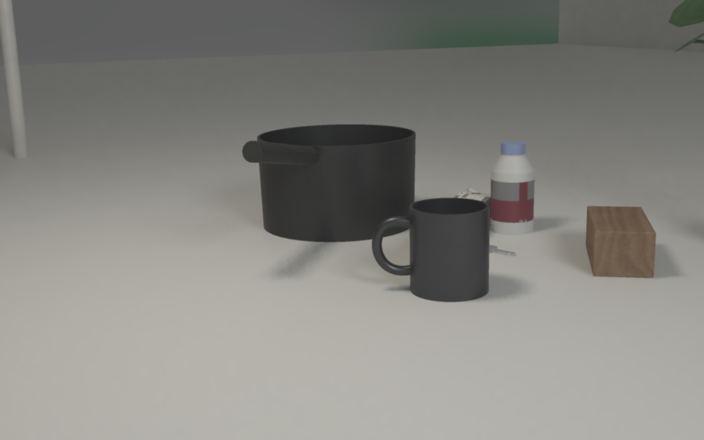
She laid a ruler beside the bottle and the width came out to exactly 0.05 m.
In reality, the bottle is 0.05 m wide.
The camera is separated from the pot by 1.01 m.
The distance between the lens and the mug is 0.8 m.
